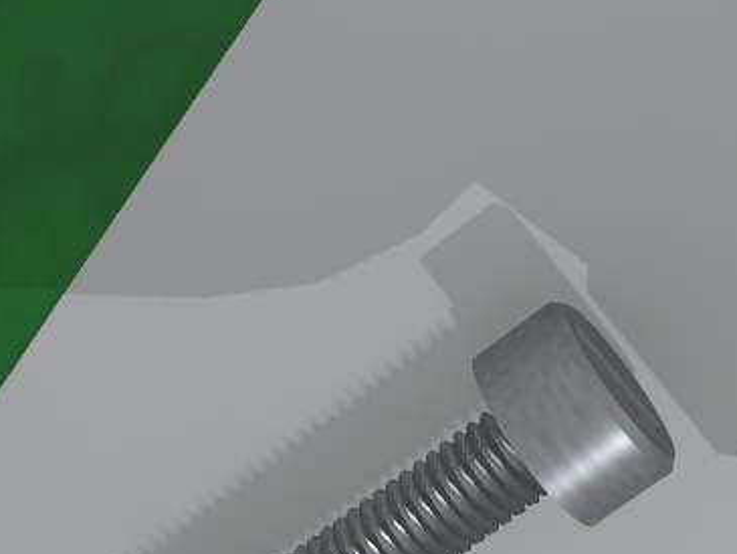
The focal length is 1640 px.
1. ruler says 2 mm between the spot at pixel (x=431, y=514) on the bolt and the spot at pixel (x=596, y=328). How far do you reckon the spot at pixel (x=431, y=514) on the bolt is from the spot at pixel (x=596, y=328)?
2 mm can't be right. It looks like about 2 cm.
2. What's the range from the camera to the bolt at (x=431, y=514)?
12.1 cm.
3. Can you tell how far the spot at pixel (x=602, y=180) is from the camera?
12.3 cm.
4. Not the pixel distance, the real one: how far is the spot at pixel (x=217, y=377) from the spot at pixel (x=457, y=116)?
2.8 cm.
